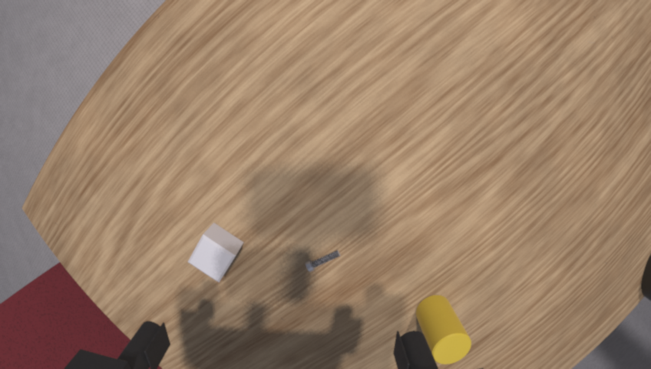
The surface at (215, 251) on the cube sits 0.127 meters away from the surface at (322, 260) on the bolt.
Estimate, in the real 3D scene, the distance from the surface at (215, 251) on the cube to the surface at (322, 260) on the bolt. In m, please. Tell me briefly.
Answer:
0.127 meters, going by the figure you gave.
